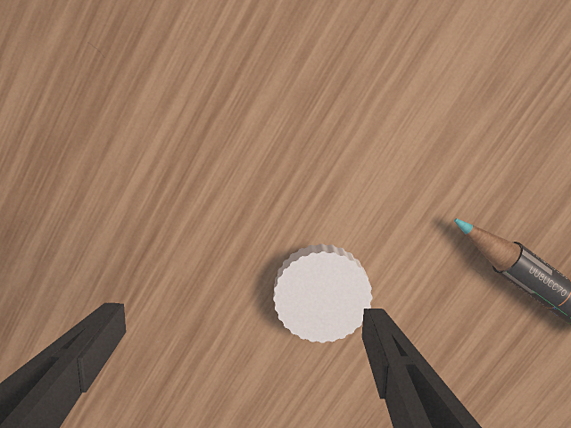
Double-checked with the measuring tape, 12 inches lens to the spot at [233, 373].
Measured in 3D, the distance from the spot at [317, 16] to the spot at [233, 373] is 8.8 inches.
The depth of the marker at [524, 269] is 10.4 inches.
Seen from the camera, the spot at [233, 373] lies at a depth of 12 inches.
